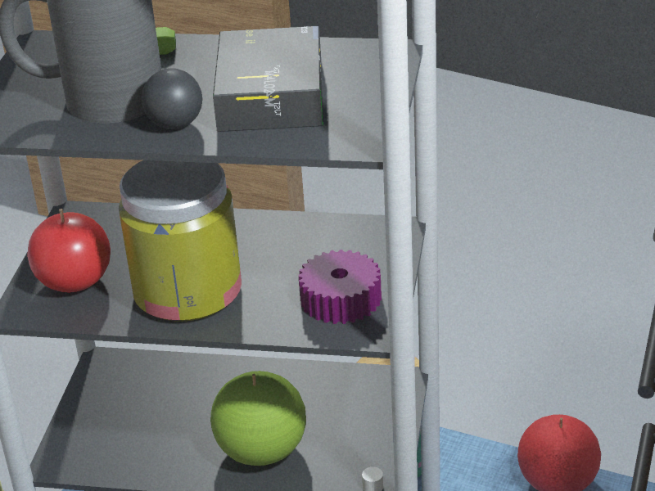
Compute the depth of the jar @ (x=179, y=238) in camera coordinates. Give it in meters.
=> About 0.953 m.
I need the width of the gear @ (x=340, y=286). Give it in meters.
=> About 0.057 m.
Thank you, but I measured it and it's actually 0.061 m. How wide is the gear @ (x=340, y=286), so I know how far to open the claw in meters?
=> 0.061 m.
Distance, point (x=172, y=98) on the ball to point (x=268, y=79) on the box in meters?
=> About 0.069 m.
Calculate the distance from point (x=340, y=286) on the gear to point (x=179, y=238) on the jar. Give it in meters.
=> About 0.128 m.
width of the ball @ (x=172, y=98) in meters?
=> About 0.041 m.
